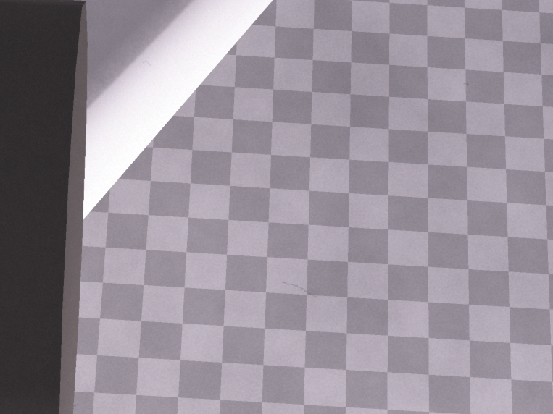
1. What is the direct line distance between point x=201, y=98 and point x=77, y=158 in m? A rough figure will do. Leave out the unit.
0.7
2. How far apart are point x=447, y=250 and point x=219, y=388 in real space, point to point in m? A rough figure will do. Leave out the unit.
0.11
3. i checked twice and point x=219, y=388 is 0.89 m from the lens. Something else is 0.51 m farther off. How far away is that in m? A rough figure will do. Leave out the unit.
1.4
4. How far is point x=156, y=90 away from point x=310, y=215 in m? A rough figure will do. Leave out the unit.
0.61
